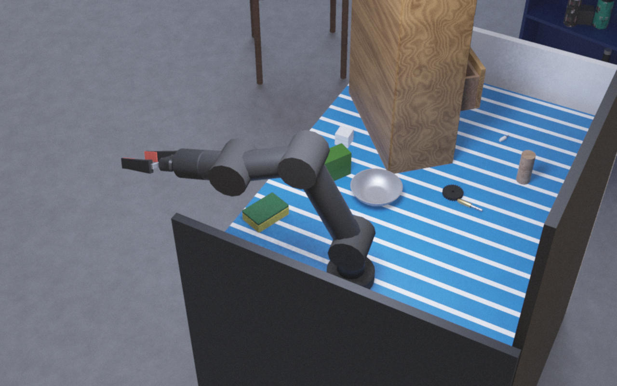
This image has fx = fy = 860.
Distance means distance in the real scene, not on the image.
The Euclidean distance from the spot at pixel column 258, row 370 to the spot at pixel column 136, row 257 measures 1.22 metres.
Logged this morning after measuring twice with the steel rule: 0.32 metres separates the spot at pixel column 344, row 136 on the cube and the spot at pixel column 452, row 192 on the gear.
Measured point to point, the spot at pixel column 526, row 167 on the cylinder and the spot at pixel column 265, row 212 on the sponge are 0.65 metres apart.
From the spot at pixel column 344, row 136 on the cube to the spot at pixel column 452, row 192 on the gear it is 0.32 metres.
